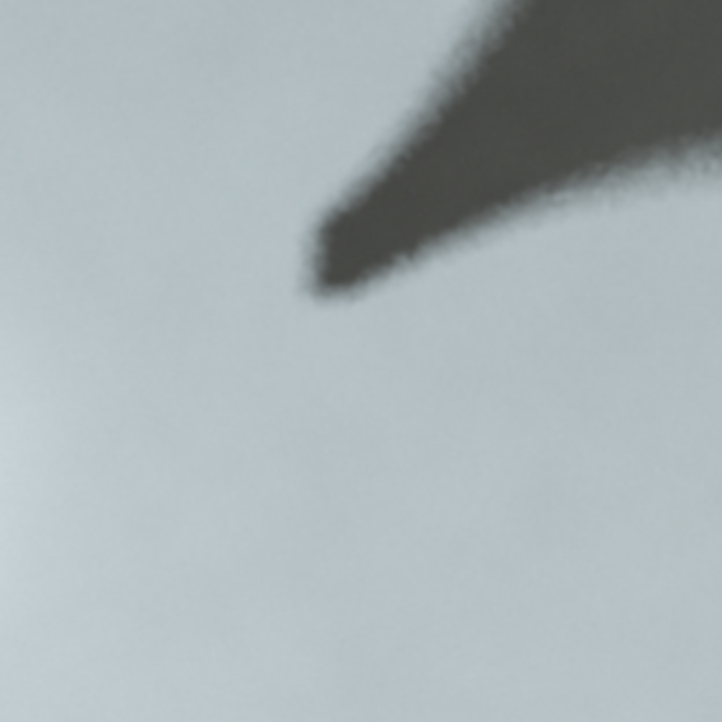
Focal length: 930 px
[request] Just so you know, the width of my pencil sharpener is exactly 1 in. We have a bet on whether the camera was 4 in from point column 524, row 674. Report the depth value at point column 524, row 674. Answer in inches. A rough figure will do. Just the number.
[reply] 6
